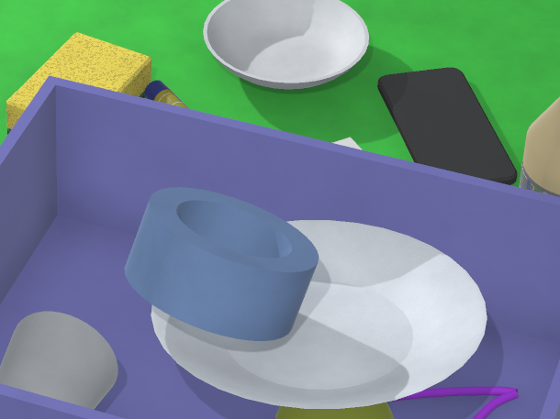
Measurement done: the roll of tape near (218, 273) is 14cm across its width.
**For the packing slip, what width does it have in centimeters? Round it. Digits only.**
14

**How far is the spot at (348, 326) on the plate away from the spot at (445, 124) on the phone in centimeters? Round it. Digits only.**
42

